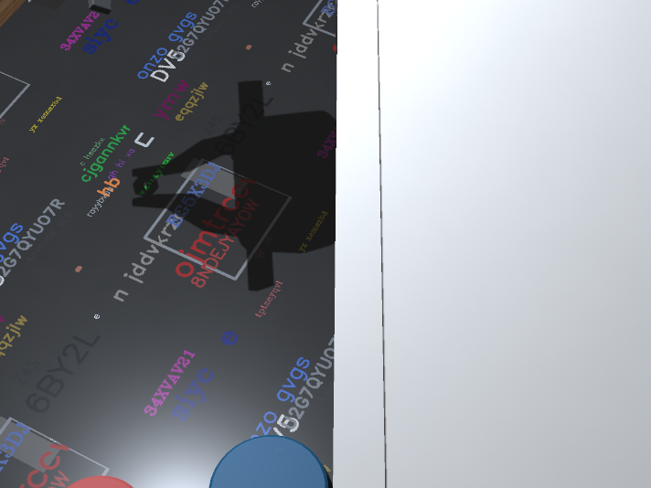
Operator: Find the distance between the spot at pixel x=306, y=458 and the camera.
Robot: approx. 0.724 metres
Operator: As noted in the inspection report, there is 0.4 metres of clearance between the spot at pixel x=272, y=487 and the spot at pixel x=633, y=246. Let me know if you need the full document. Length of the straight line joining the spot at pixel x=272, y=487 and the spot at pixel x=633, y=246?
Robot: 0.4 metres
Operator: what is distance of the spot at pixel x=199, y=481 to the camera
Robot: approx. 0.848 metres
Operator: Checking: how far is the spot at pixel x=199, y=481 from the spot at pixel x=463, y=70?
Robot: approx. 0.513 metres
